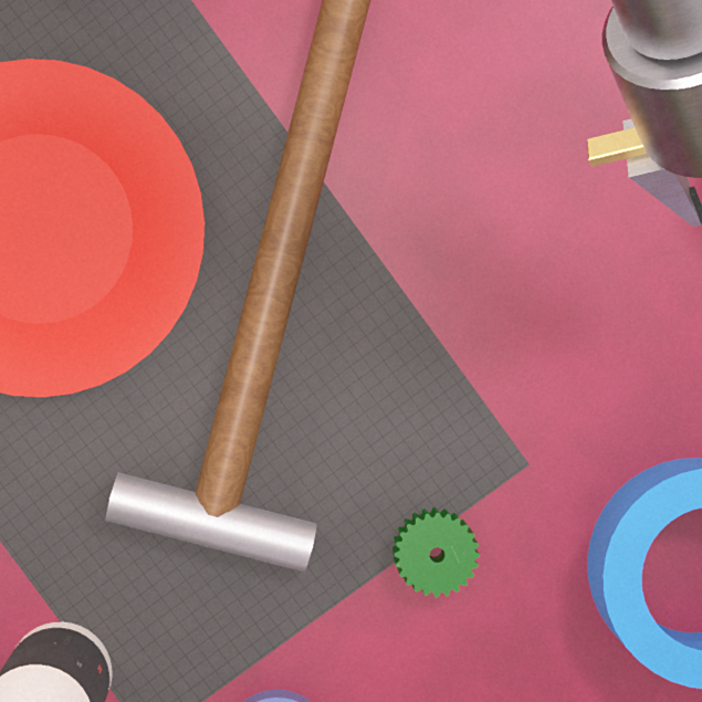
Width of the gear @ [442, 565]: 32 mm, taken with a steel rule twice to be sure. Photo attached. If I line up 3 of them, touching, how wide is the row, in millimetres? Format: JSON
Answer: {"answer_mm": 96}
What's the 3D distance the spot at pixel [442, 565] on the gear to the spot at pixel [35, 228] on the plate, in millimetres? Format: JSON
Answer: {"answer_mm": 208}
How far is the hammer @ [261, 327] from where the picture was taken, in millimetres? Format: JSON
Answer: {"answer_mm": 714}
